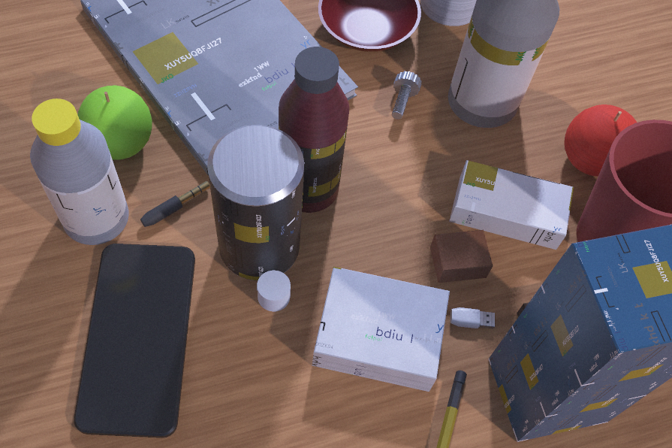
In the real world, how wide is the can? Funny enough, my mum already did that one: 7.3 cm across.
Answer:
7.3 cm
